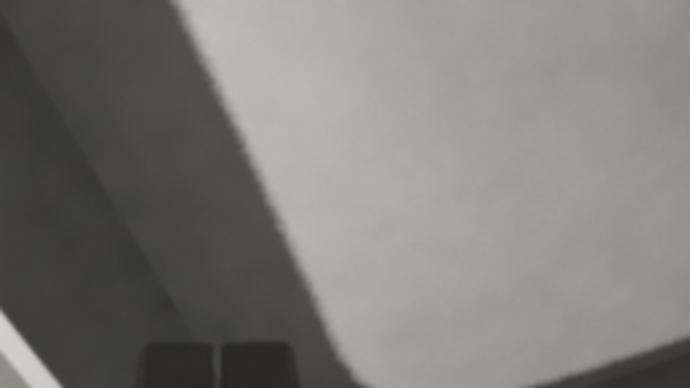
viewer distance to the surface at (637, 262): 237 mm
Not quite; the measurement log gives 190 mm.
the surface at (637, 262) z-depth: 190 mm
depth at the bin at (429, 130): 161 mm
